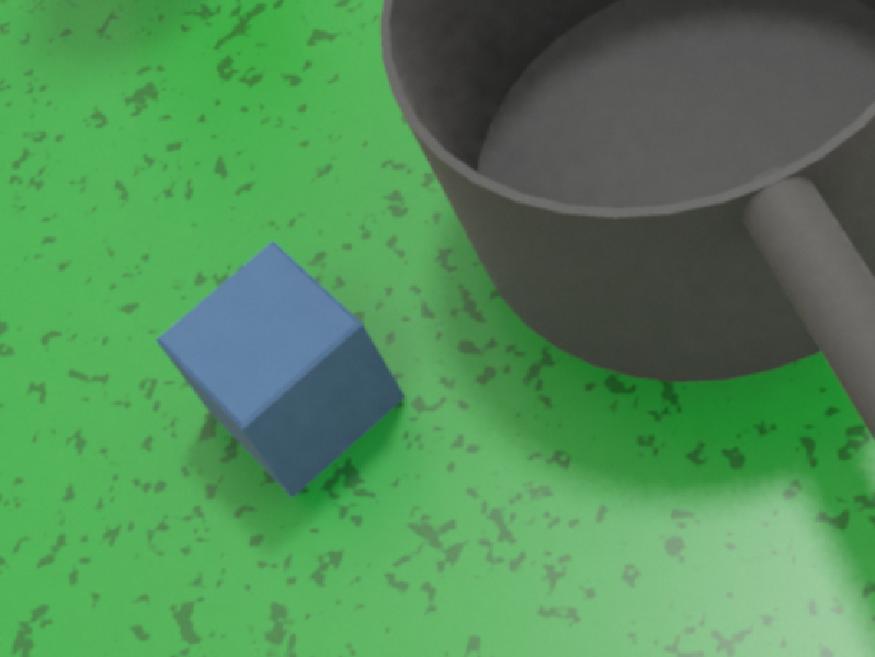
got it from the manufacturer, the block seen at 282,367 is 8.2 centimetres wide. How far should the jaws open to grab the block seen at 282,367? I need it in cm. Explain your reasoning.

Physical size = 8.2 cm, as given
There's nothing to calculate: the width is 8.2 cm.
